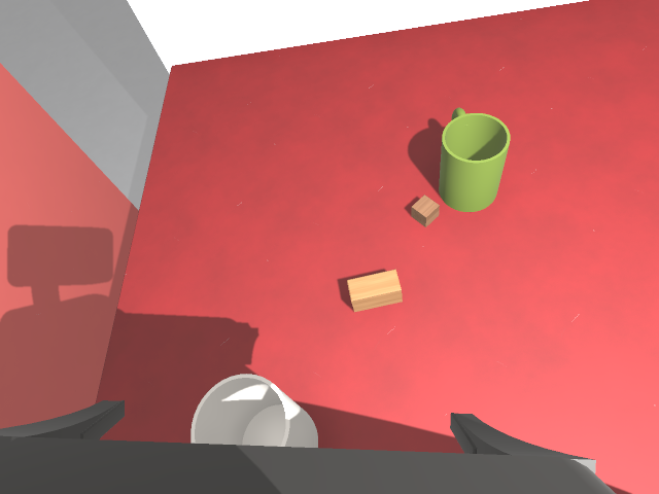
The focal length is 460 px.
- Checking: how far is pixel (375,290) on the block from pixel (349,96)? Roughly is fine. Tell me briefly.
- They're about 32 centimeters apart.
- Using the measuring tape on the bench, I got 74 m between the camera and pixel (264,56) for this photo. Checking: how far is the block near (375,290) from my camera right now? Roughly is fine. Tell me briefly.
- Roughly 47 centimeters from the viewpoint.
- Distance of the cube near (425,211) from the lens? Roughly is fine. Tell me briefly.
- Maybe 52 centimeters.
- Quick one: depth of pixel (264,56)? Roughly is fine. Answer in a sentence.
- It looks closer to 74 centimeters, so I'd double-check that 74 m.
